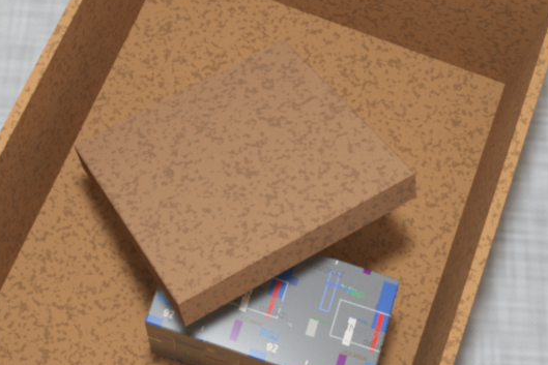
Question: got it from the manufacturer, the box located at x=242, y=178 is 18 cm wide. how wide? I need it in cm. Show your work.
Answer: Physical size = 18.0 cm (from the question)
No estimate is needed, so the answer is 18.0 cm.
